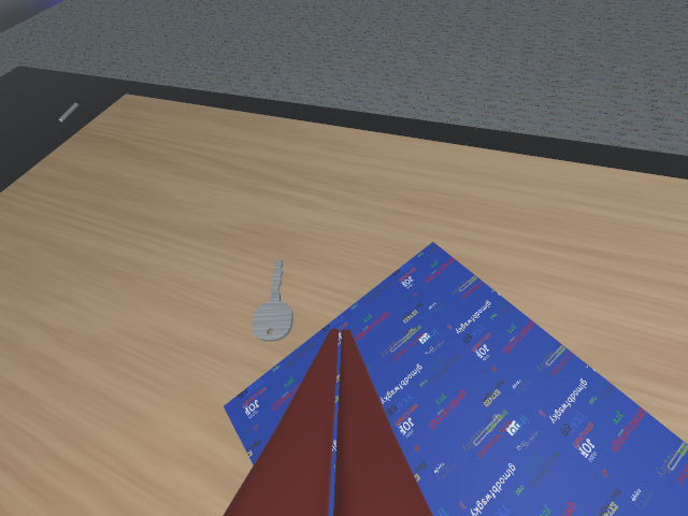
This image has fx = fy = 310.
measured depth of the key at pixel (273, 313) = 0.186 m
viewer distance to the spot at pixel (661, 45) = 1.808 m
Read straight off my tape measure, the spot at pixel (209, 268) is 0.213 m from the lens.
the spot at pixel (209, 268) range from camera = 0.213 m
